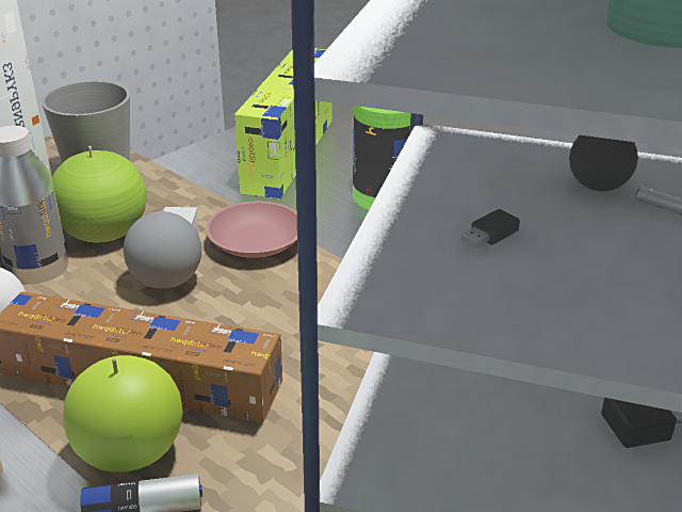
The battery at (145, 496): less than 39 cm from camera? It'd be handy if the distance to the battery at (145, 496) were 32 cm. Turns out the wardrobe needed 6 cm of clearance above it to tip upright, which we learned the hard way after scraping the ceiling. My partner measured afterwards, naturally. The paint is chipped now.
no
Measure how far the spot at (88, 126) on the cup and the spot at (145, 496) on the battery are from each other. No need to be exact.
about 40 cm
